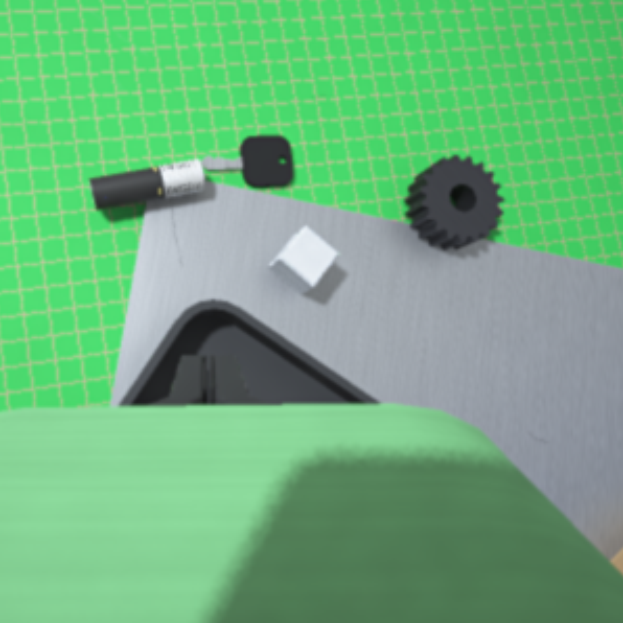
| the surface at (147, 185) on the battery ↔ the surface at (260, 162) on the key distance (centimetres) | 5.9 |
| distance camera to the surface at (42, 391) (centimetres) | 20.7 |
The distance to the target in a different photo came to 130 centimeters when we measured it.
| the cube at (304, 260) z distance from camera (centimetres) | 23.3 |
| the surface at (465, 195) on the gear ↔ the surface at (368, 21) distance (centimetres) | 10.5 |
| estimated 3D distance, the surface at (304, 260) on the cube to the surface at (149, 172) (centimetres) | 7.8 |
